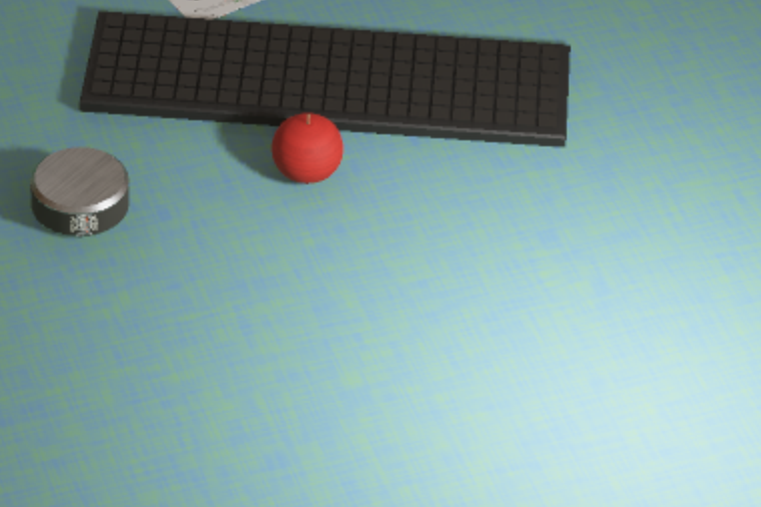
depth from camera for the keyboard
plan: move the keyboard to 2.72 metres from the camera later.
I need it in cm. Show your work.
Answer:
Physical span: about 43.1 cm
Opposite edges: (89, 60), (566, 96)
Span in pixels = sqrt((566 - 89)^2 + (96 - 60)^2) = 478 px
Focal length: about 3410 px
Depth = focal length * physical span / span in pixels = 3410 * 43.1 / 478 = 307.5 cm
